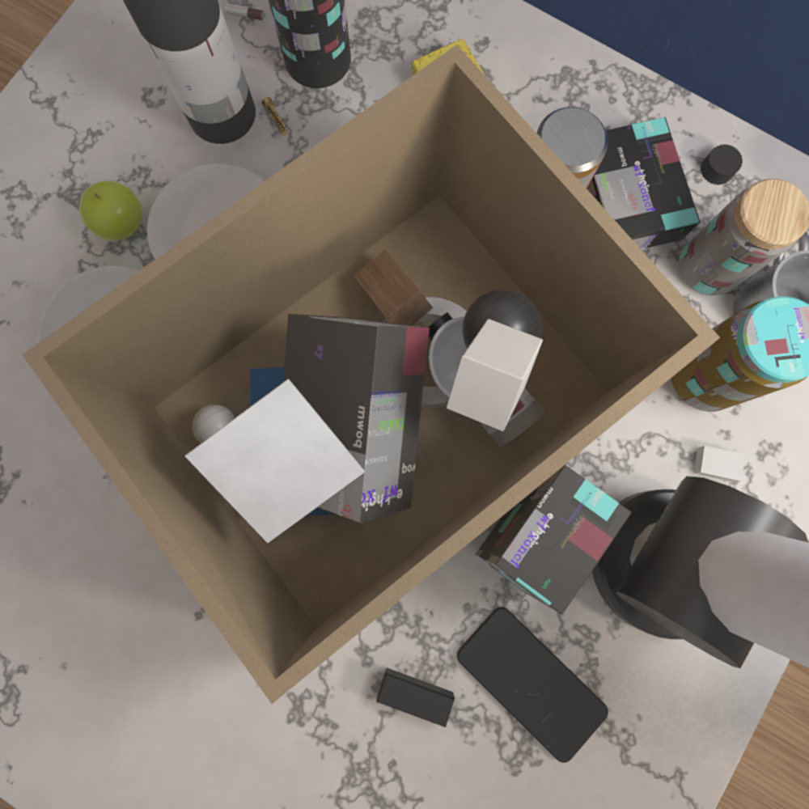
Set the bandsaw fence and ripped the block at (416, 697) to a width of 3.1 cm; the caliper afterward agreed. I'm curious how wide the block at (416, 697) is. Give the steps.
True size ≈ 3.1 cm (given)
So the width is 3.1 cm.
